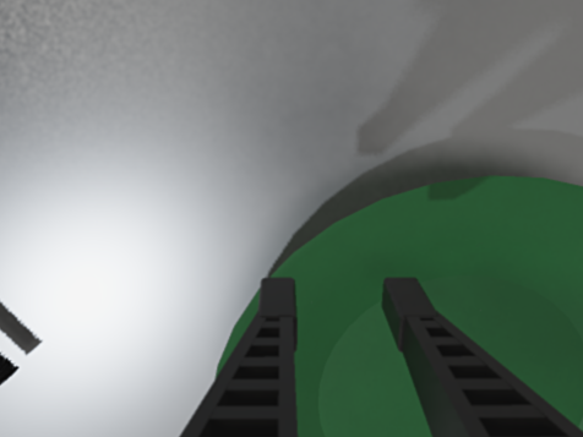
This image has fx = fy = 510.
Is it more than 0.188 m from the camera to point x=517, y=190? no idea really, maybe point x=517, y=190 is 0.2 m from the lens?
No
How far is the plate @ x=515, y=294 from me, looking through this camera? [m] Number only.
0.191
